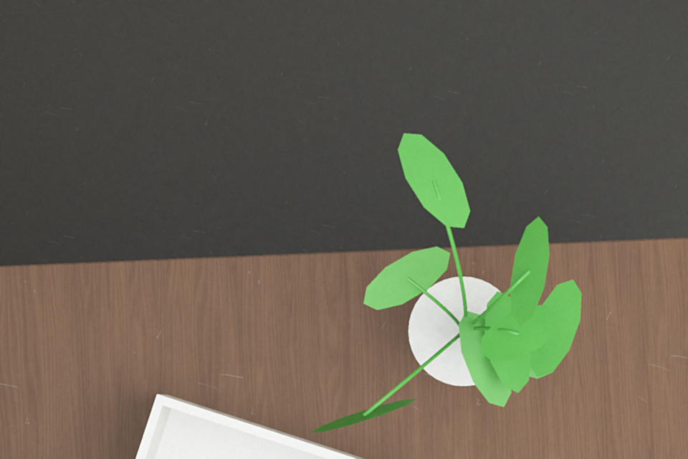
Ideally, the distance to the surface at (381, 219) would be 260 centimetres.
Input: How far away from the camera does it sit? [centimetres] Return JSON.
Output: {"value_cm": 301}
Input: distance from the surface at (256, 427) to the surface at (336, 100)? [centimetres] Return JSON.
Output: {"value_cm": 97}
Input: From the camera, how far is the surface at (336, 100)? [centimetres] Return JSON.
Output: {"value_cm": 303}
